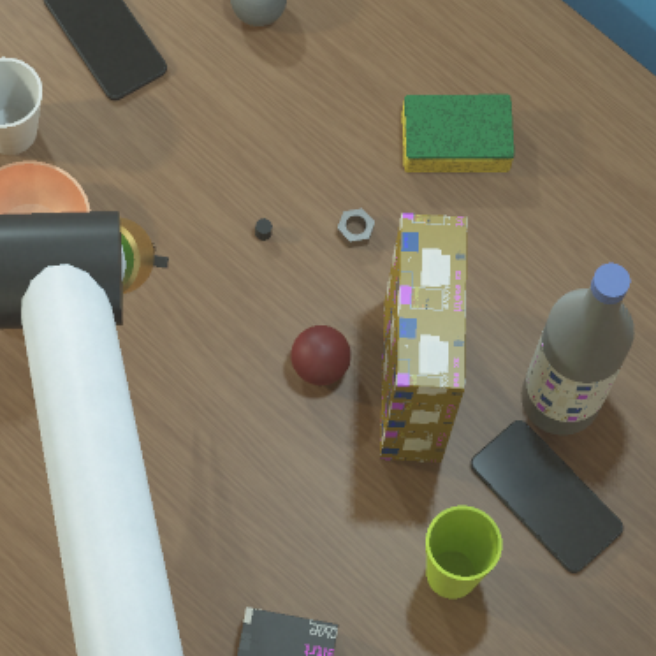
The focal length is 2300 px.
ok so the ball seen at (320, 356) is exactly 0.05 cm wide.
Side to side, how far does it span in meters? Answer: I think there's been a mix-up: it looks like 0.05 metres, not 0.05 cm.
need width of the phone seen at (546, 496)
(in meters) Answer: 0.07 metres.
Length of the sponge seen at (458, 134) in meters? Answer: 0.11 metres.
